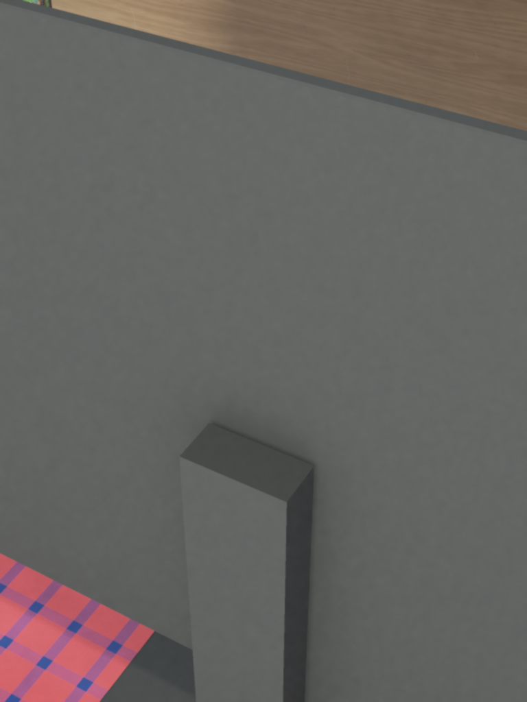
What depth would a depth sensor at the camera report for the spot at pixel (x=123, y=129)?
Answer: 0.447 m
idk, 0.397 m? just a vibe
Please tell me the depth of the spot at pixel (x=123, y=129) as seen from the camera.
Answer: 0.447 m
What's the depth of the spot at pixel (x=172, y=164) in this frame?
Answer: 0.444 m
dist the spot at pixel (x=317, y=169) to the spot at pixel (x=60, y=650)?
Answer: 0.467 m
